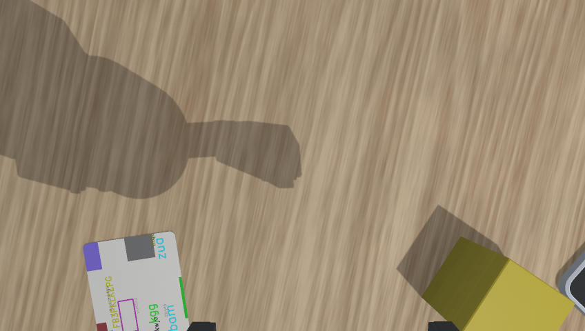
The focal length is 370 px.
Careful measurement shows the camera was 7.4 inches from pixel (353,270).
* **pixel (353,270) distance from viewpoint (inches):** 7.4
